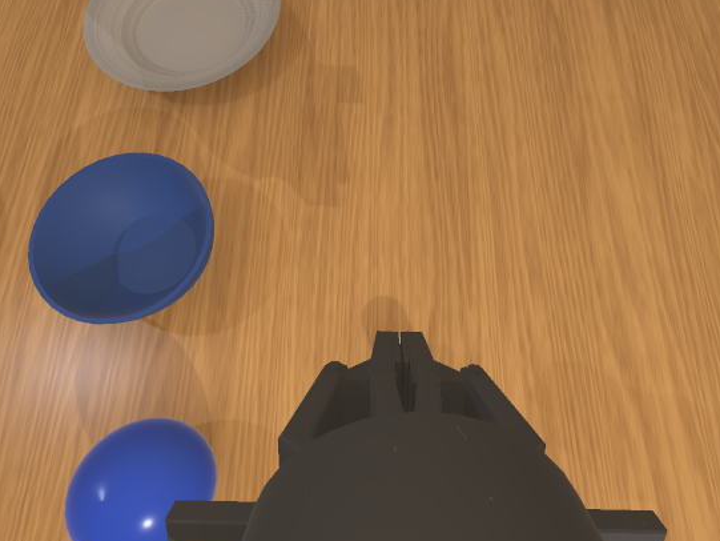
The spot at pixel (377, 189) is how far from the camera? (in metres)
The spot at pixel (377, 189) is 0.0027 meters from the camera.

About 0.292 meters, going by the photo. Is 0.0027 meters a typo?

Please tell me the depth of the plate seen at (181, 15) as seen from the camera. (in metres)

The camera is 0.345 meters from the plate seen at (181, 15).

